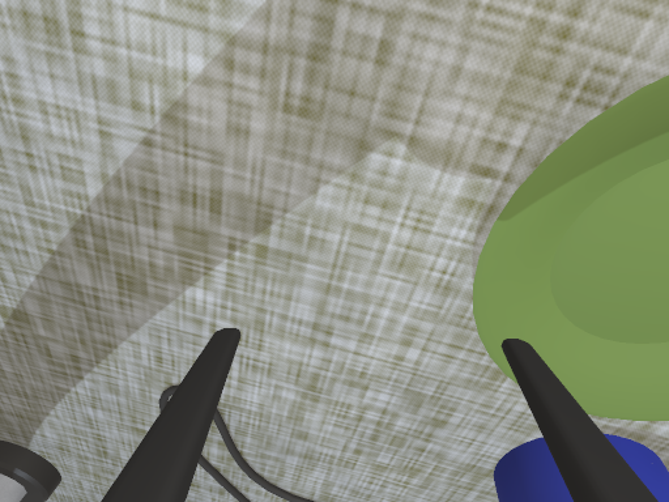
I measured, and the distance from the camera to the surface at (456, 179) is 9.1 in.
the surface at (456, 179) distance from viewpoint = 9.1 in
